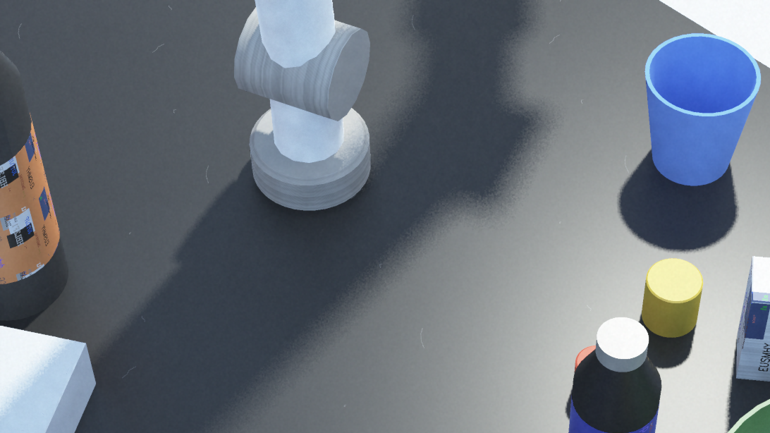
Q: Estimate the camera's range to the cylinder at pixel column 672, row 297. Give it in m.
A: Approximately 1.259 m
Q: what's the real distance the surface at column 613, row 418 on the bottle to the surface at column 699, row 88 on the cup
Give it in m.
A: Approximately 0.346 m
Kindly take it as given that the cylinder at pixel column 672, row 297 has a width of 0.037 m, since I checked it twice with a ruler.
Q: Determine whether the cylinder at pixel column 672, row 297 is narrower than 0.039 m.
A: Yes
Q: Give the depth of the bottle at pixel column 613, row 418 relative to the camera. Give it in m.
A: Approximately 1.118 m
